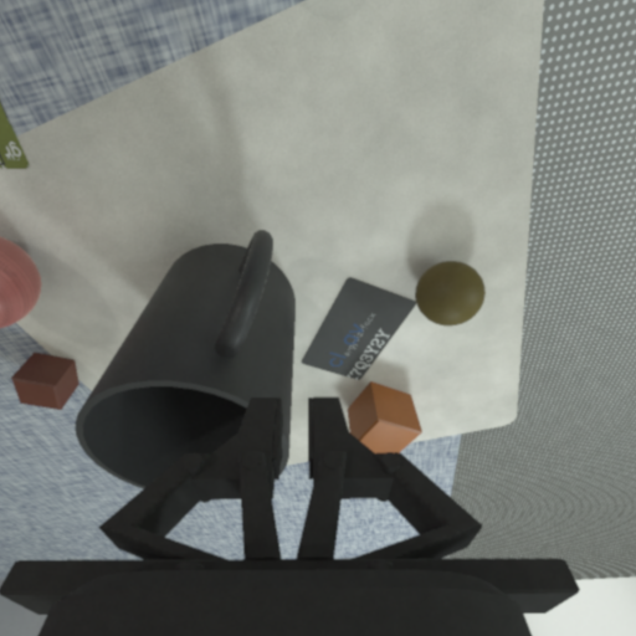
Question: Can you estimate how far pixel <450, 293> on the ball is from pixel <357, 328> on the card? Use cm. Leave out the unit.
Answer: 7.7

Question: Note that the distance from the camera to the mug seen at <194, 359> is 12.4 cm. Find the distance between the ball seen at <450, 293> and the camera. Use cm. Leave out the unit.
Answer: 18.5

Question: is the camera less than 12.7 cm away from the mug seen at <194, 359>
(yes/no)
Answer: Yes.

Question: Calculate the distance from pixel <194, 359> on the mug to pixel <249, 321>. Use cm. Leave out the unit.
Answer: 2.5

